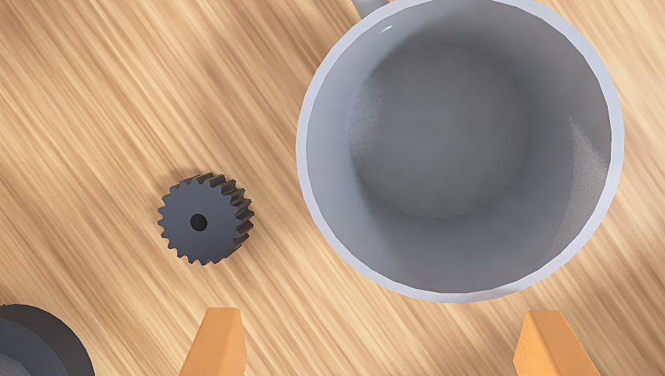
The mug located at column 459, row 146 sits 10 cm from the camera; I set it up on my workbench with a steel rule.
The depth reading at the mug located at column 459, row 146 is 10 cm.
